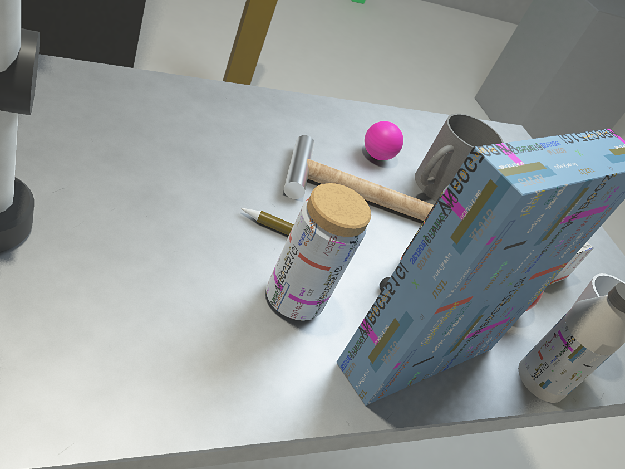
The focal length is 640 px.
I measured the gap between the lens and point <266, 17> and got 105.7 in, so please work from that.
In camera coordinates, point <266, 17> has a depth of 105.7 in.
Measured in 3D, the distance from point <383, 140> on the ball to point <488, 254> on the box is 22.2 in.
